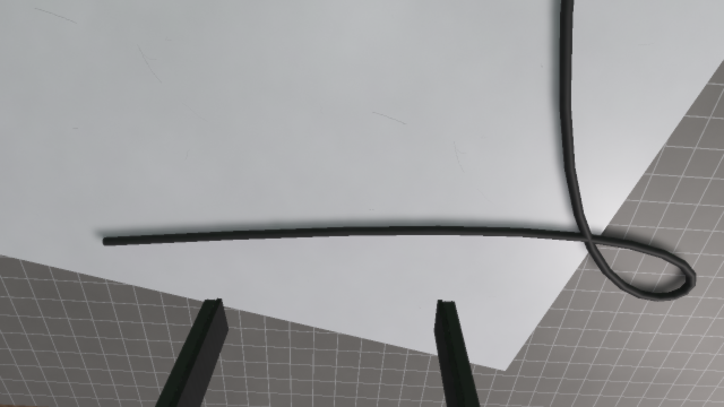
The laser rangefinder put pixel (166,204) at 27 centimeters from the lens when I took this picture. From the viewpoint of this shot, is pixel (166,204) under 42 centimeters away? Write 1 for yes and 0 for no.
1

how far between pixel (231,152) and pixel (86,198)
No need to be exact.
Straight line: 10 centimeters.

